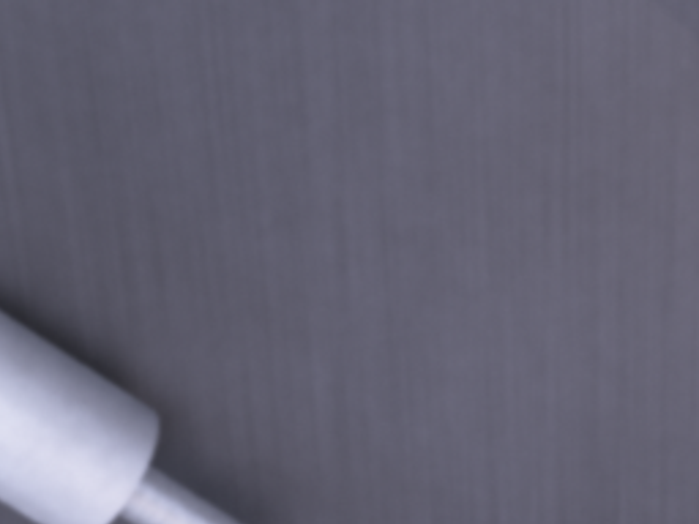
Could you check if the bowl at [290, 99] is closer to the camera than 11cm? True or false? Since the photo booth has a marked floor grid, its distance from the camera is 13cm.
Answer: False.
